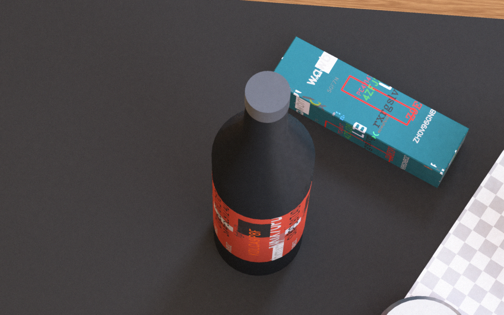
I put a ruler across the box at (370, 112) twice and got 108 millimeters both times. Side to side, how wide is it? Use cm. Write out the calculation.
Actual size ≈ 10.8 cm (given)
No estimate is needed, so the answer is 10.8 cm.
